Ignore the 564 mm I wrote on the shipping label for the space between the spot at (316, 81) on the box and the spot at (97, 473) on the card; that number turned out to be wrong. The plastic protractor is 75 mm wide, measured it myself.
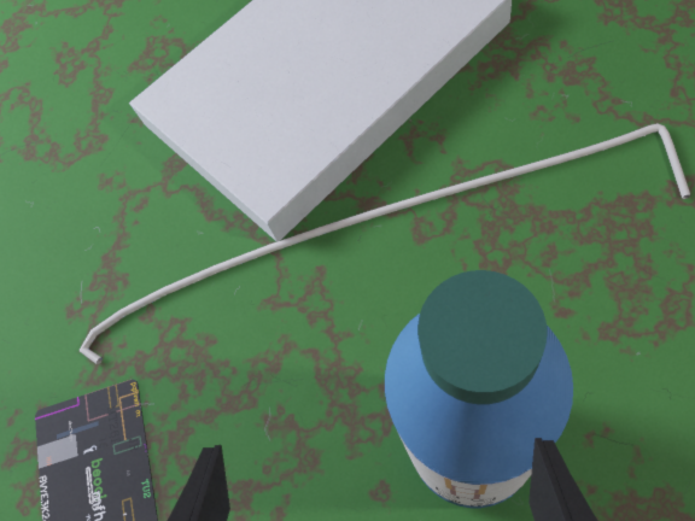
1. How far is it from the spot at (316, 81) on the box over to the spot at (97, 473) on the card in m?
0.233 m
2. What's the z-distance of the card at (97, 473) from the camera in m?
0.325 m
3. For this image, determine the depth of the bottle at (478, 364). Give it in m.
0.152 m
